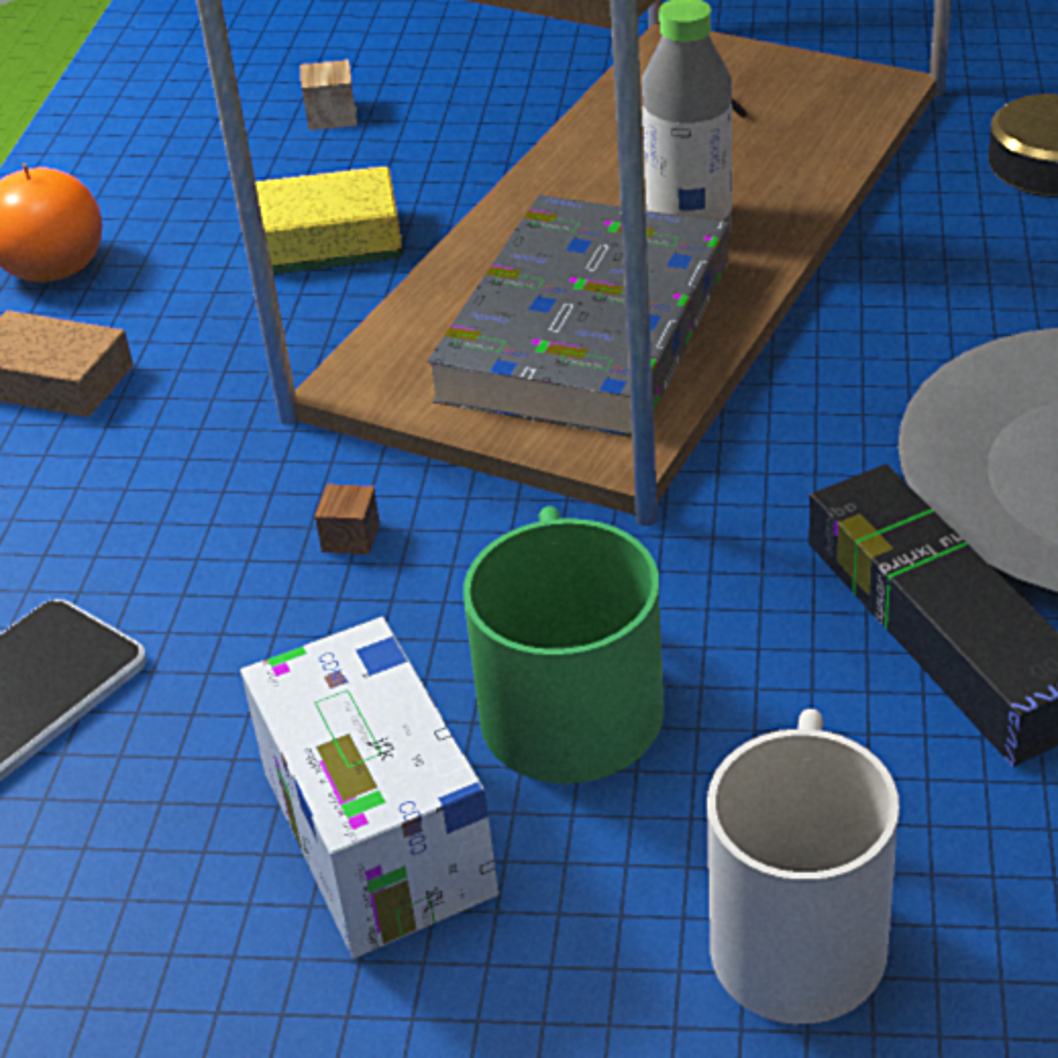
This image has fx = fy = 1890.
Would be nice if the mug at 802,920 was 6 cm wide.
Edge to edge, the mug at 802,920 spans 7 cm.
